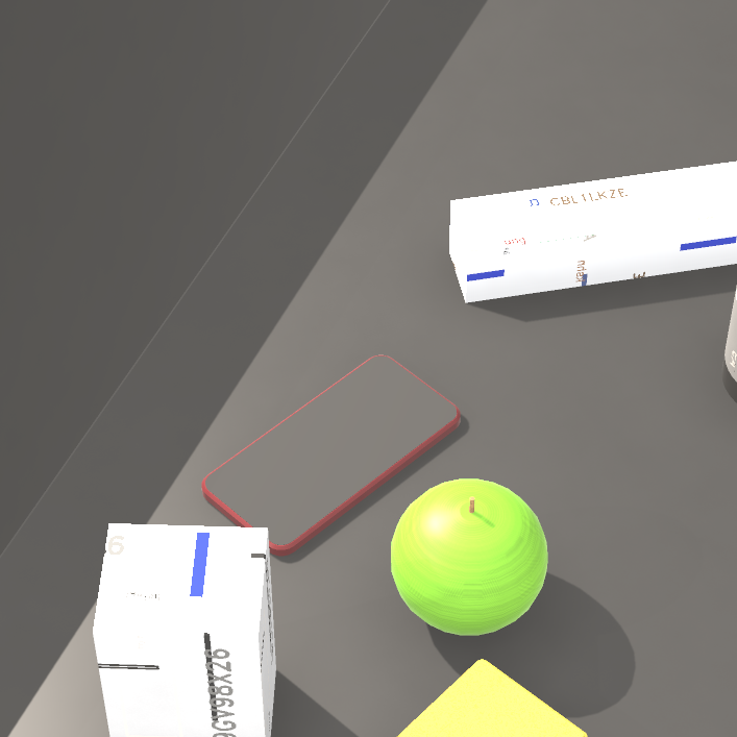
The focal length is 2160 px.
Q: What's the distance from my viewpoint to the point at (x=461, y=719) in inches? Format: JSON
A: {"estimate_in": 40.4}
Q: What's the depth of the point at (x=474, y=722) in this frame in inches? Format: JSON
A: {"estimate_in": 40.3}
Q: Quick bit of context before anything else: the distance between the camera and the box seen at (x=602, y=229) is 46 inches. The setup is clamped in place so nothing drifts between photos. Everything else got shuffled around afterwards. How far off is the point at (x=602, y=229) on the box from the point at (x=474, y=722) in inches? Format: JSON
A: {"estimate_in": 12.6}
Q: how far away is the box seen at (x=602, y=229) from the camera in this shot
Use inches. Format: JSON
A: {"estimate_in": 46}
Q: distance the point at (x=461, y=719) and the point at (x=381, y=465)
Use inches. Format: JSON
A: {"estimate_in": 6.9}
